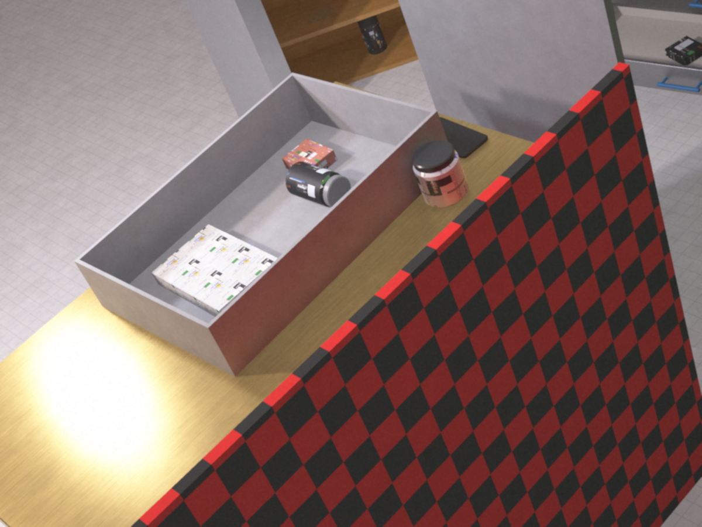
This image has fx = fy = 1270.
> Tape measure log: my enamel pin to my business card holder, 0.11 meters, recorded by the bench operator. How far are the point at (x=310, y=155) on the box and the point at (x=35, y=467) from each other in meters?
0.8 meters.
